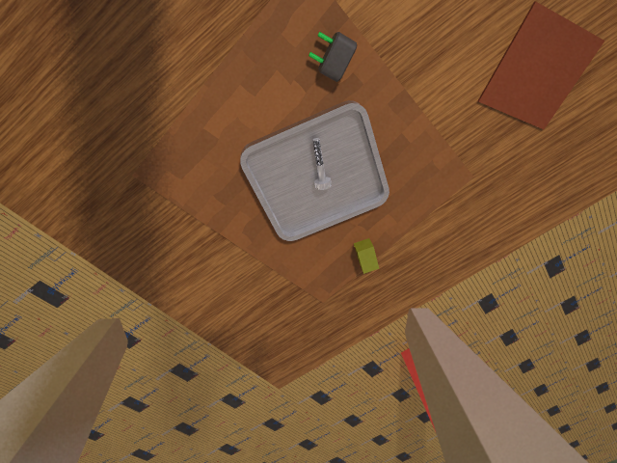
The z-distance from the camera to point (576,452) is 6.7cm.
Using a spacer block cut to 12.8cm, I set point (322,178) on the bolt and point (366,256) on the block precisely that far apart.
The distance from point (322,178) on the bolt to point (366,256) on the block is 12.8cm.
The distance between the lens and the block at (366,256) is 46.3cm.
